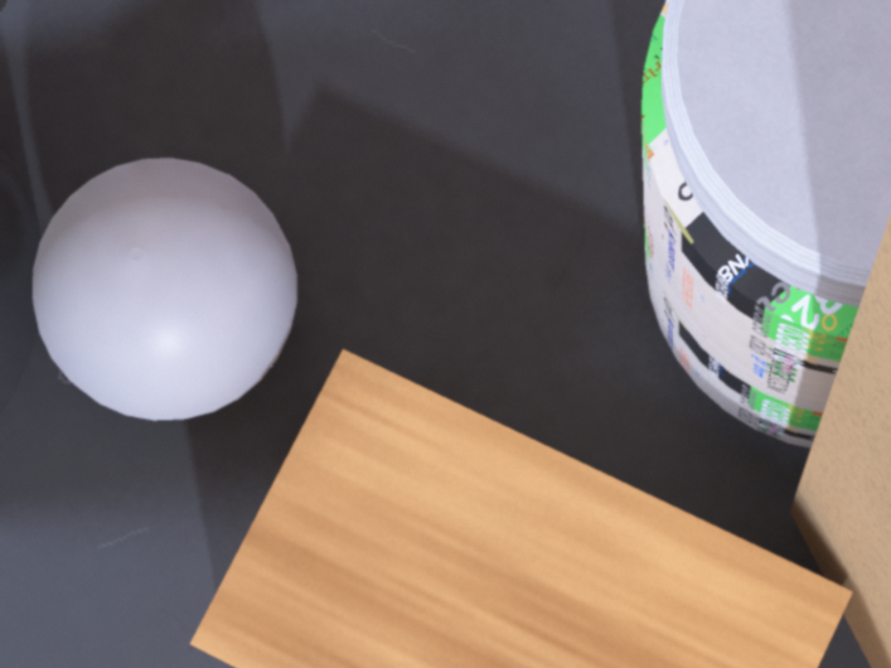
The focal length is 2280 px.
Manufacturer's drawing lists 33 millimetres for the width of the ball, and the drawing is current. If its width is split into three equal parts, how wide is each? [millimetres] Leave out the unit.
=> 11
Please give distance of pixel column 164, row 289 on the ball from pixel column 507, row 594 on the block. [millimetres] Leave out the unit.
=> 56
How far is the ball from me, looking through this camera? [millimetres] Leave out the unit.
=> 280
